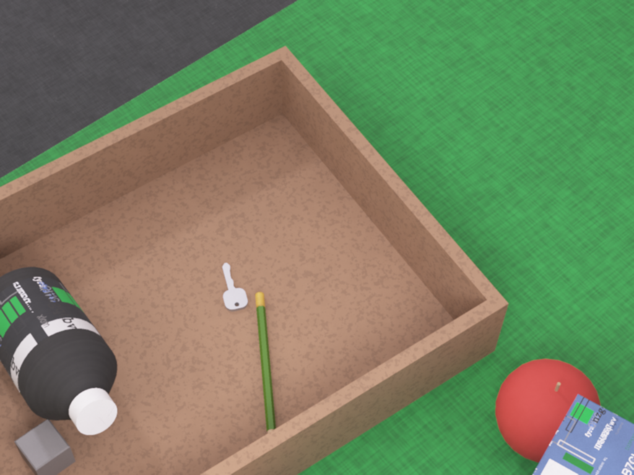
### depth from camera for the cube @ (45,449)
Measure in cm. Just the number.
88.4

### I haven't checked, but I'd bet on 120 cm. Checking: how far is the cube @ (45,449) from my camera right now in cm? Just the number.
88.4

